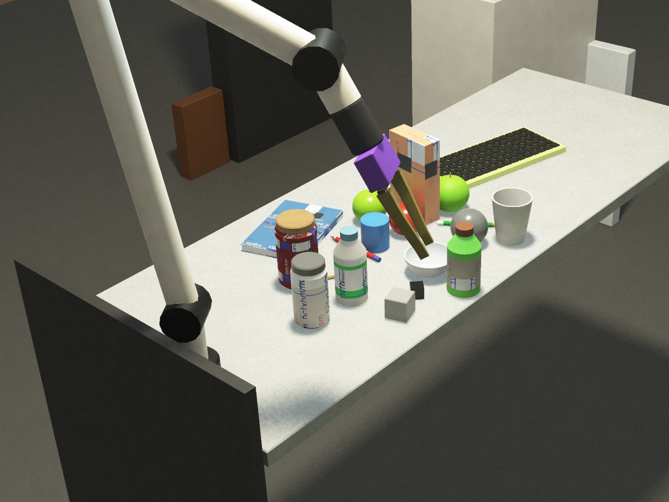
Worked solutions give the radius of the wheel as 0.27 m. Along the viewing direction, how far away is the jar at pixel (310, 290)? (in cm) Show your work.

Real size ~ 12.7 cm
Edges: (307, 252), (312, 328)
Apparent size = sqrt((312 - 307)**2 + (328 - 252)**2) = 76 px
Focal length ~ 1100 px
Depth = focal length * real size / apparent size = 1100 * 12.7 / 76 = 183.8 cm
